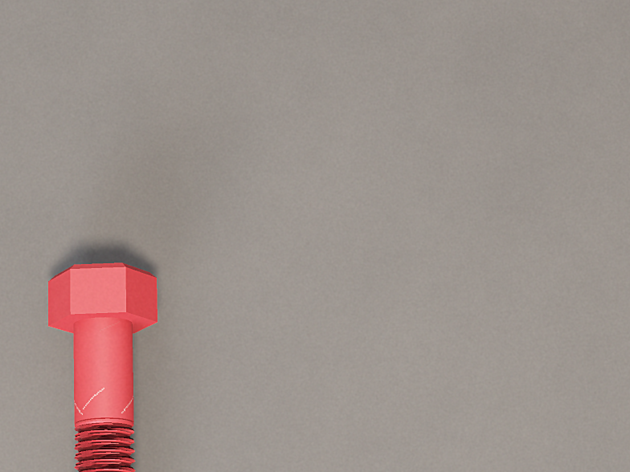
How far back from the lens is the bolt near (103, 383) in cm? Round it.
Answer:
57 cm
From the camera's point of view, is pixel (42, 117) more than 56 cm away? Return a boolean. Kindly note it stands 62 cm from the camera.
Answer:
true
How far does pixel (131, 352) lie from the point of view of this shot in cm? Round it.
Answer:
59 cm
